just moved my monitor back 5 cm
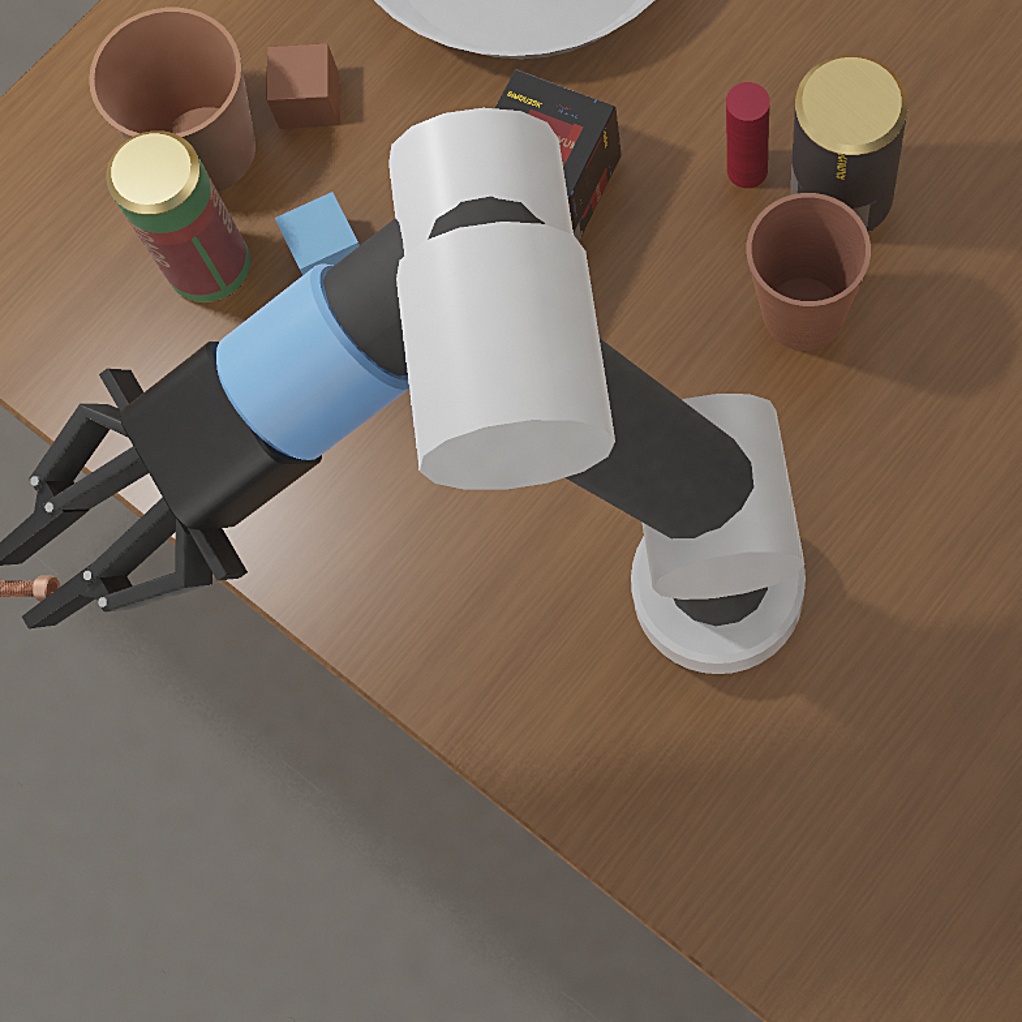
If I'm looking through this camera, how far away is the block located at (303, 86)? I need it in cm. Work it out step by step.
Real size ~ 4.4 cm
Edges: (267, 86), (338, 86)
Size in the image = 338 - 267 = 71 px
Focal length ~ 2000 px
Depth = focal length * real size / size in the image = 2000 * 4.4 / 71 = 123.9 cm
